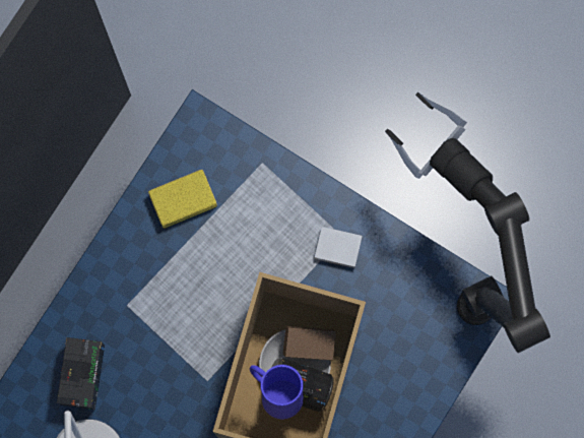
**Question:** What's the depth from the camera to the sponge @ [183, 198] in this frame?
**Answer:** The camera sees the sponge @ [183, 198] at a depth of 388 cm.

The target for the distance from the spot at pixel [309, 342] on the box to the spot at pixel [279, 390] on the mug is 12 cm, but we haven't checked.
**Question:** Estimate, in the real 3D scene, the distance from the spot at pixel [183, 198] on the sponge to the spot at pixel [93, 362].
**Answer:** The direct distance between the spot at pixel [183, 198] on the sponge and the spot at pixel [93, 362] works out to 36 cm.

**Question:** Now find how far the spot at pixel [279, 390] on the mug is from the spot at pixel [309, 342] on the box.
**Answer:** The distance from the spot at pixel [309, 342] on the box to the spot at pixel [279, 390] on the mug is 13 cm.

